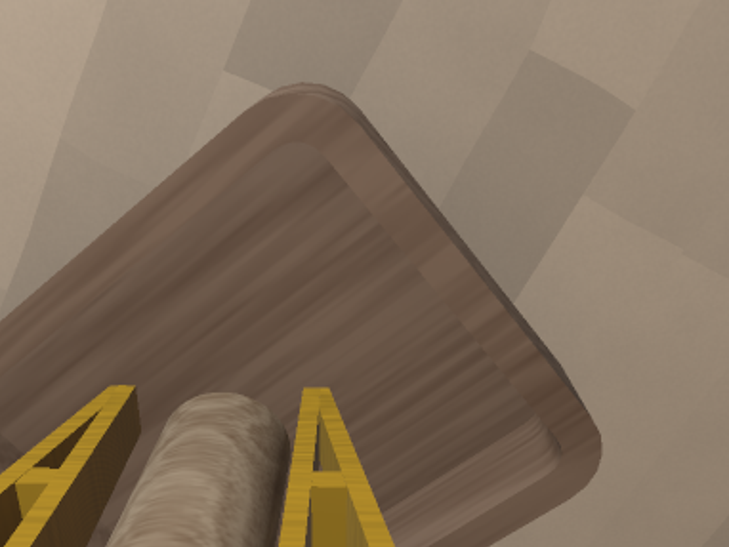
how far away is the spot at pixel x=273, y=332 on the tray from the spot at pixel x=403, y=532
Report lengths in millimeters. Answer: Looks like 47mm.
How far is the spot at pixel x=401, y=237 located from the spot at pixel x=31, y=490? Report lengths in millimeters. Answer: It comes to 64mm.
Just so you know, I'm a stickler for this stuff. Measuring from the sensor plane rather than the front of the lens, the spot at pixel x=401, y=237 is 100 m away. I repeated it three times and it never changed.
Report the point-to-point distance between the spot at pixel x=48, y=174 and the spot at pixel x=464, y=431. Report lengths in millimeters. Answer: About 92mm apart.
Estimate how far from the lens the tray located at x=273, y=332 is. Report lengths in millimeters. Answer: It's 124mm away.
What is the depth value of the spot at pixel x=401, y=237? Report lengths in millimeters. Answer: 100 m can't be right. It looks like about 100mm.
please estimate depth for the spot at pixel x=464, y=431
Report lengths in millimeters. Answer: 132mm from the camera.
